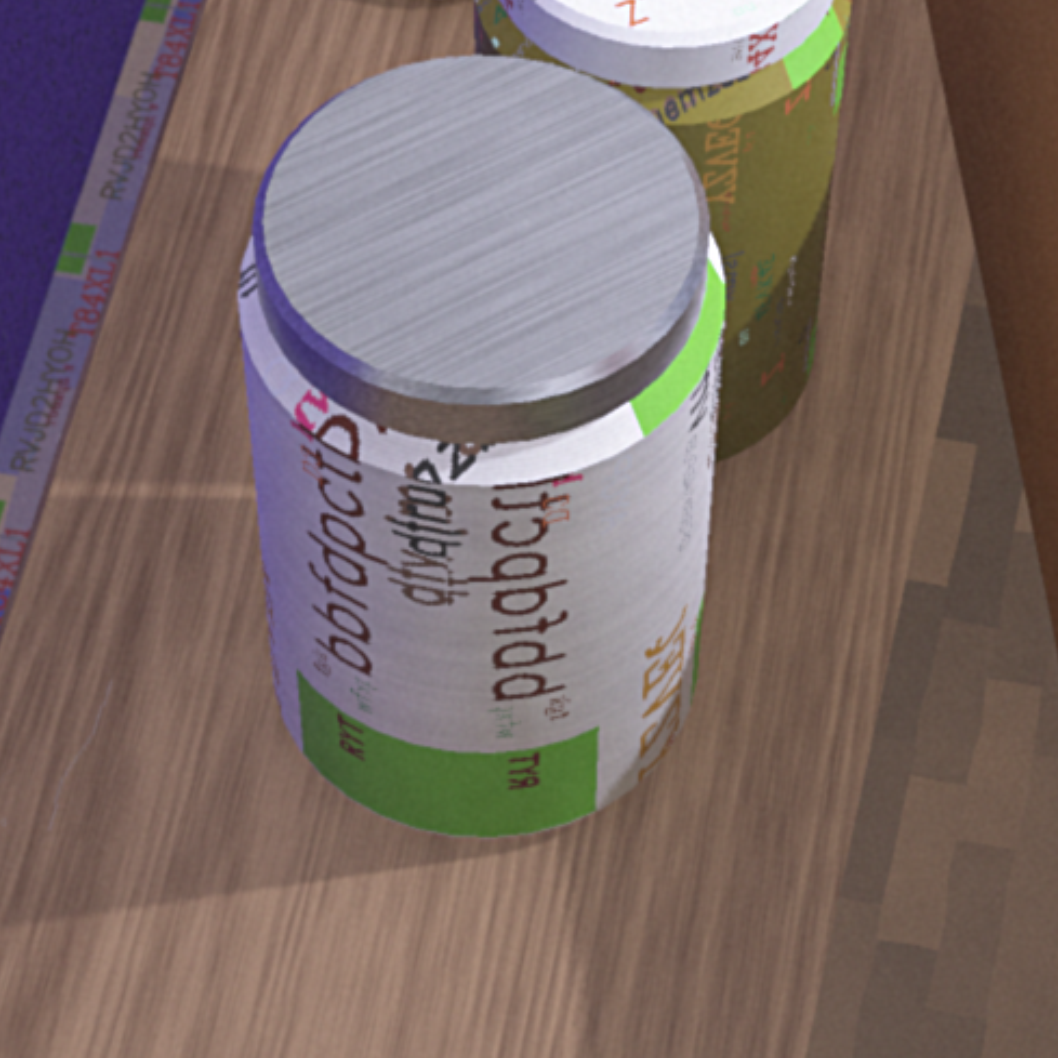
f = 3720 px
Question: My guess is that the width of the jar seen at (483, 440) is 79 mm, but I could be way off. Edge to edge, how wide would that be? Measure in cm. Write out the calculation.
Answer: Distance from the camera ≈ 66.5 cm
Edges: (252, 446), (712, 446)
Apparent span = 712 - 252 = 460 px
True span = distance from the camera * apparent span / focal length = 66.5 * 460 / 3720 = 8.2 cm
